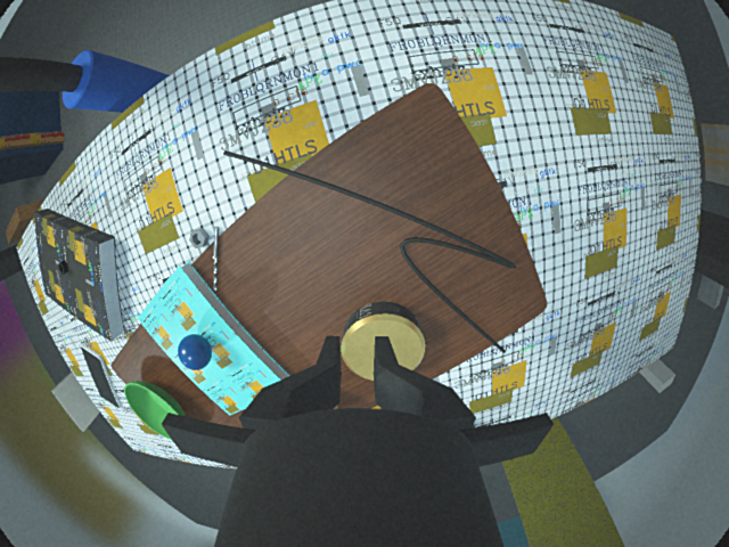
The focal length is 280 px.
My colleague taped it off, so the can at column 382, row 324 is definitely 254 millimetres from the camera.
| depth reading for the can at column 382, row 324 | 254 millimetres |
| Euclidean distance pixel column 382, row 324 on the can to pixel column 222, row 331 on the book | 181 millimetres |
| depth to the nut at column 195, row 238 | 259 millimetres |
